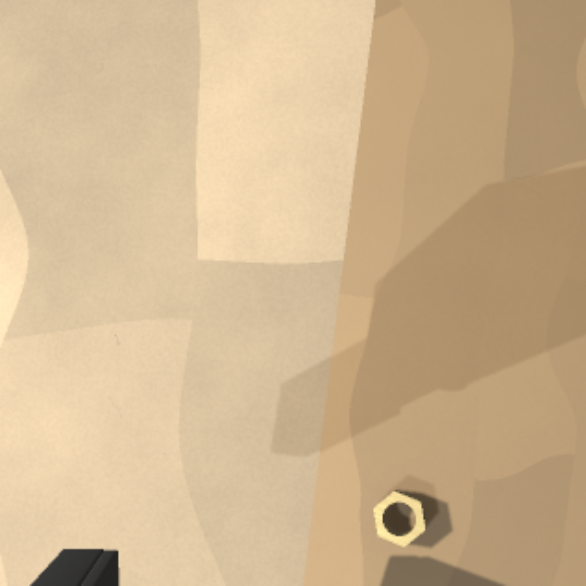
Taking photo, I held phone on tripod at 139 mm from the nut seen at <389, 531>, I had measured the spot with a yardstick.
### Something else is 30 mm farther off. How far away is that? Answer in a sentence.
It works out to 169 mm.

